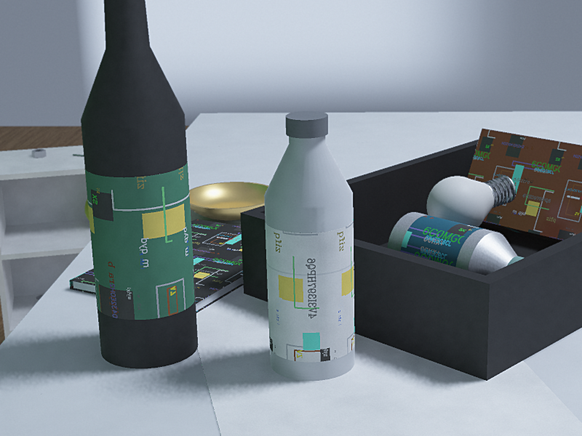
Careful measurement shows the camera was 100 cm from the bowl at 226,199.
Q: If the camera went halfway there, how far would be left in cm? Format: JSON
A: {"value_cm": 50}
